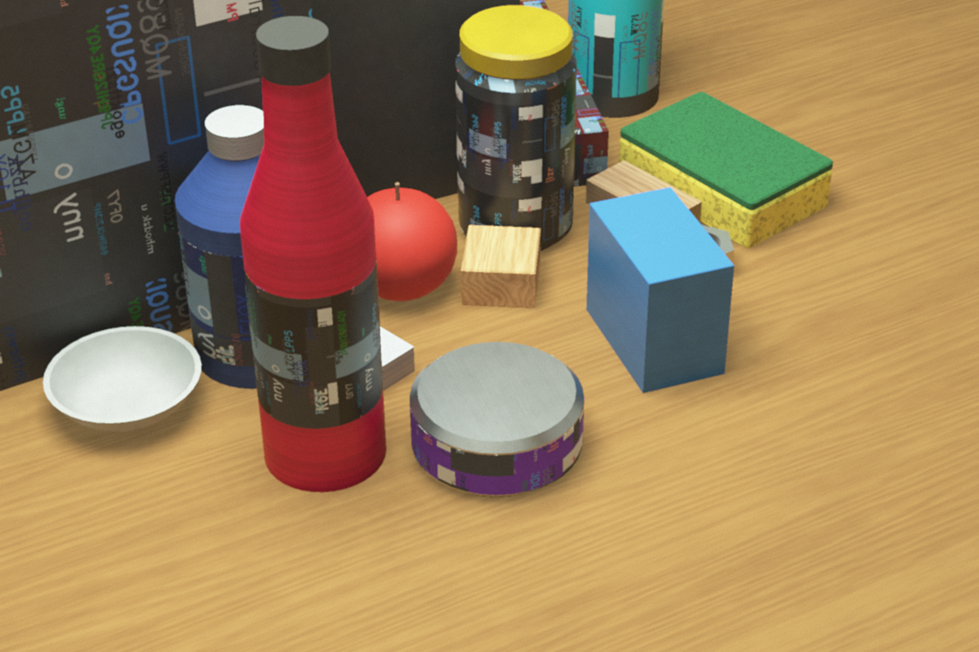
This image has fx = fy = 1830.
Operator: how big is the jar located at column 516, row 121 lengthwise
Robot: I make the jar located at column 516, row 121 about 122 millimetres.
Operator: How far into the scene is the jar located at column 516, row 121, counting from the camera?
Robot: 982 millimetres, roughly.
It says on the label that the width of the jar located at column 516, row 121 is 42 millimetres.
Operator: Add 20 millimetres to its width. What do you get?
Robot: Going by the figure you gave, it's 62 millimetres.
